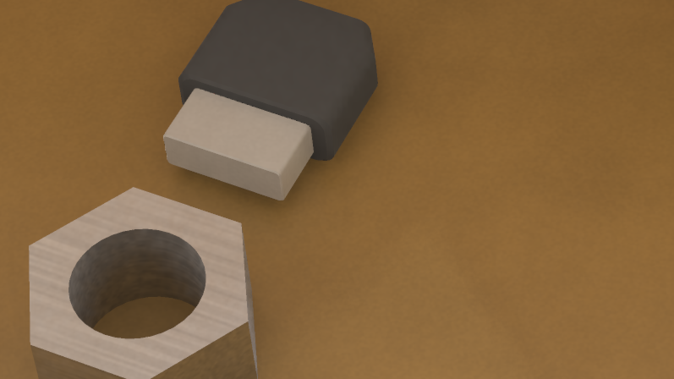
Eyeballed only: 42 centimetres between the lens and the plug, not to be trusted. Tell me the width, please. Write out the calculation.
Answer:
Distance ≈ 52.2 cm
Edge pixels: (187, 65), (354, 121)
Apparent span = √((354 - 187)² + (121 - 65)²) = 176 px
Focal length ≈ 3270 px
Actual span = distance · apparent span / focal length = 52.2 · 176 / 3270 = 2.8 cm
